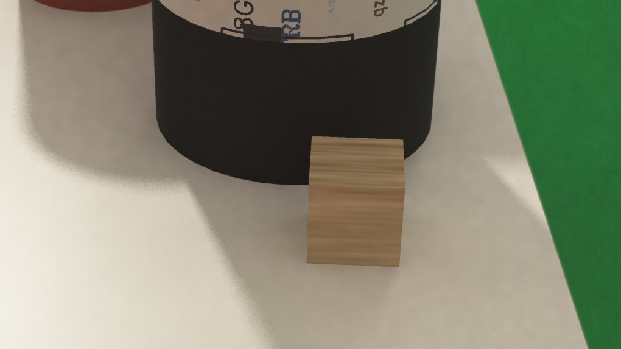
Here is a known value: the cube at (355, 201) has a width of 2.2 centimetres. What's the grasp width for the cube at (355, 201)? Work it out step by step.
Physical size: about 2.2 cm, as given
Answer: 2.2 cm
